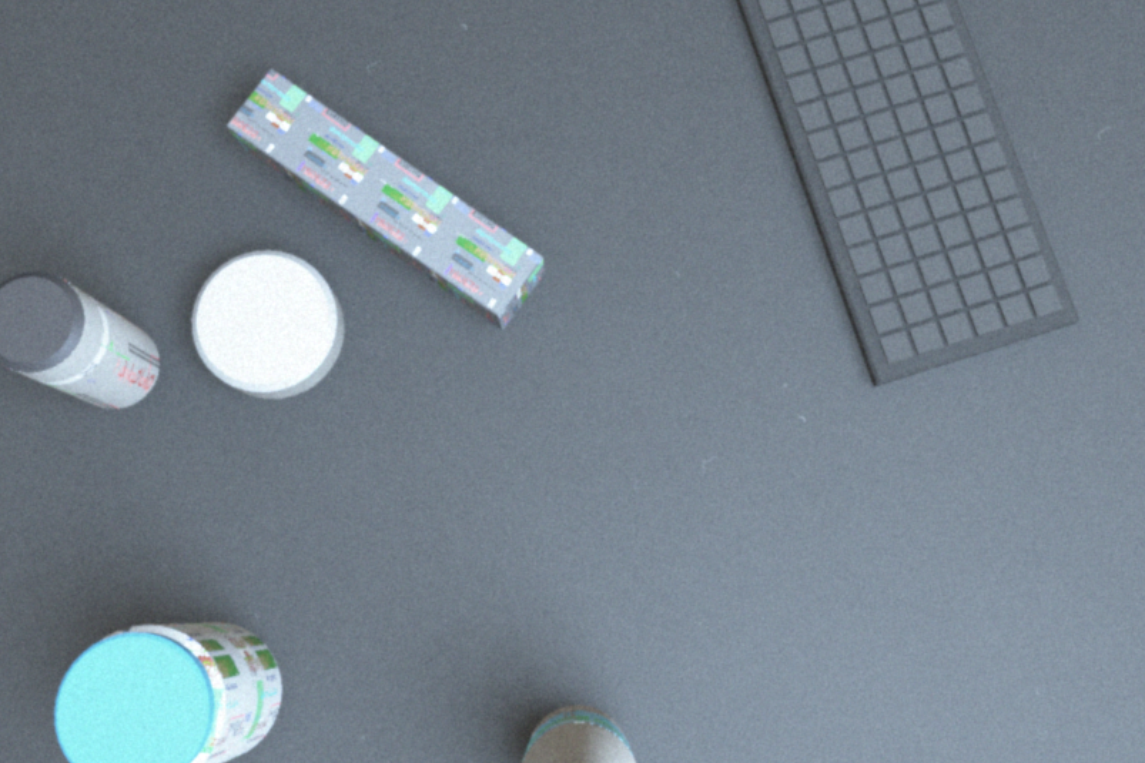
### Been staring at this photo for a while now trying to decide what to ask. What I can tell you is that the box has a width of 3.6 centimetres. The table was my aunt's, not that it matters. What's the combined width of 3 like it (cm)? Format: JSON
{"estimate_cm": 10.8}

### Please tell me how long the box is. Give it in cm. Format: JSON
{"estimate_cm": 15.2}

